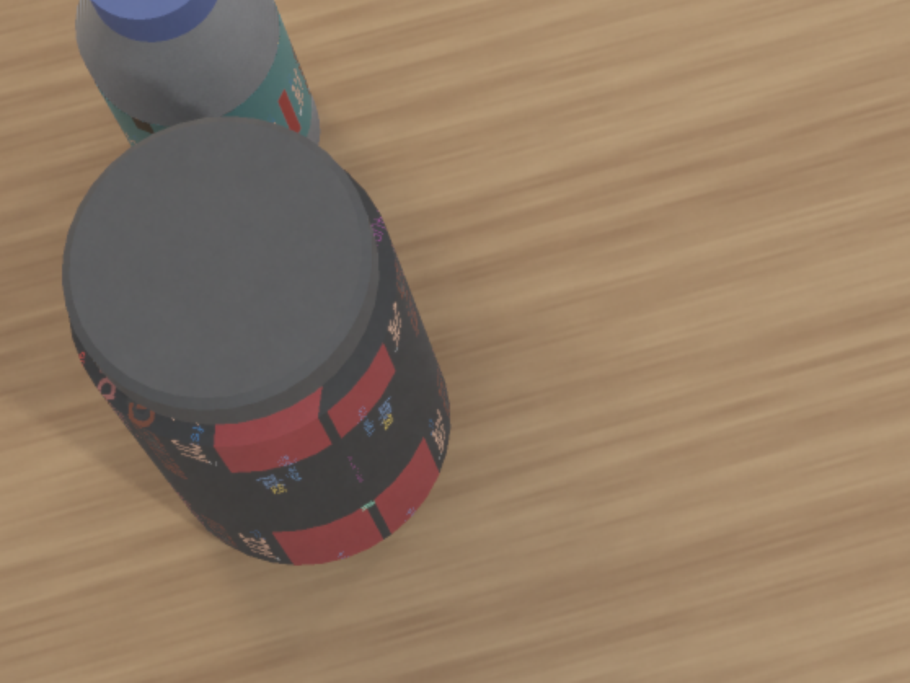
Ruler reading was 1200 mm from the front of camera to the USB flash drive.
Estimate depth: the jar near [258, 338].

620 mm

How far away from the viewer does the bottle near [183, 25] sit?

681 mm

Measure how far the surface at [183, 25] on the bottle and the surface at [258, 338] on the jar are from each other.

94 mm

